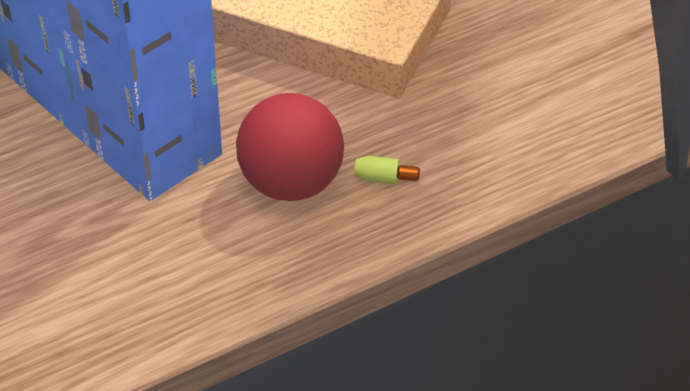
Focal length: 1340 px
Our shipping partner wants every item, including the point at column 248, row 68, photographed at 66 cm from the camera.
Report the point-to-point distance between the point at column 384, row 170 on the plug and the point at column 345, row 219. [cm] 3.9
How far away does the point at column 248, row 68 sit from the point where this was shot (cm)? 89.9
